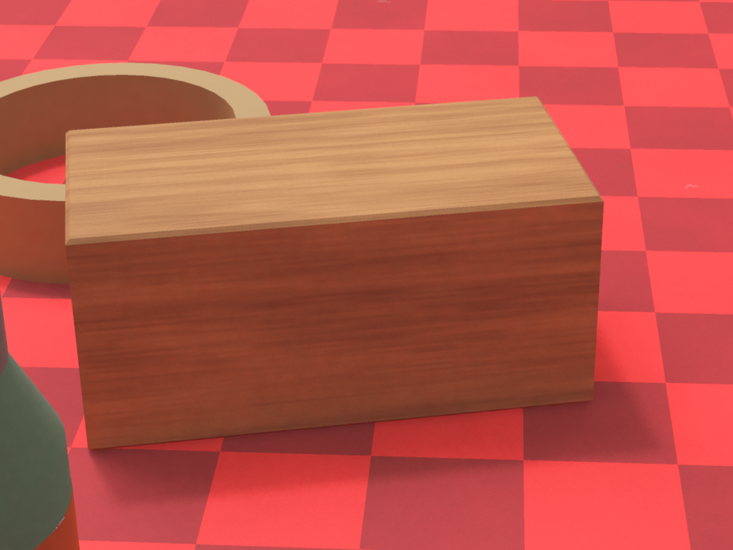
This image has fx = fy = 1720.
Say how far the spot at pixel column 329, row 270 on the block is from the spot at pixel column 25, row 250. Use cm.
11.2 cm

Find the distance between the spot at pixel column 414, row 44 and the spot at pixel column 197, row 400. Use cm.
25 cm

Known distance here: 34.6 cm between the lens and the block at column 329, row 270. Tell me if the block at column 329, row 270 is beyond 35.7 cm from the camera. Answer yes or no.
no

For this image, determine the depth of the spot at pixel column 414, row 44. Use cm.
56.4 cm

